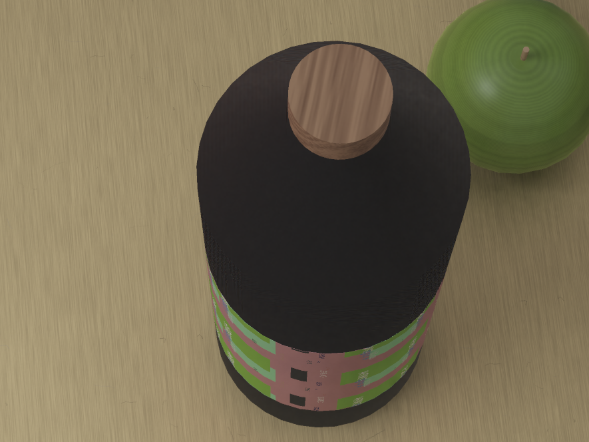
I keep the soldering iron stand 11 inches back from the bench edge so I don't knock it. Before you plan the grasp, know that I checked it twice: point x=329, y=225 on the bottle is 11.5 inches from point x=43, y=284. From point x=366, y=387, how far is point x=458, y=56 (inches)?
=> 5.7
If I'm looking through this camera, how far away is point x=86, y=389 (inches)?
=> 36
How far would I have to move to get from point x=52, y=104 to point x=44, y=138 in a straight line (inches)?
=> 0.6
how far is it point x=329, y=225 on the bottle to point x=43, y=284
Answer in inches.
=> 11.5
